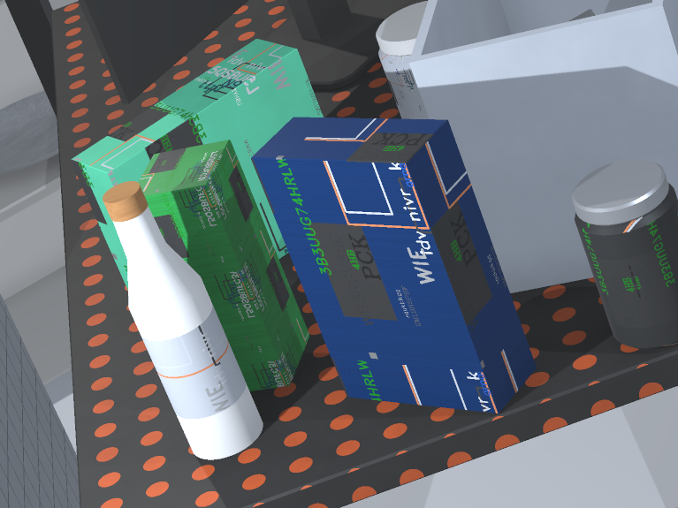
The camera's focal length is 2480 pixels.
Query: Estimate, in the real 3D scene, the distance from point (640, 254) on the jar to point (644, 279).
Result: roughly 2 cm
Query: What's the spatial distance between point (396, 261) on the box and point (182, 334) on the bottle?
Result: roughly 18 cm
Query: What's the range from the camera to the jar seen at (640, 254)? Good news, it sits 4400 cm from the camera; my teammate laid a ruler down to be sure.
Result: I think there's been a mix-up: it looks like 181 cm, not 4400 cm.
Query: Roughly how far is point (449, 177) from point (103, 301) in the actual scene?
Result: roughly 53 cm
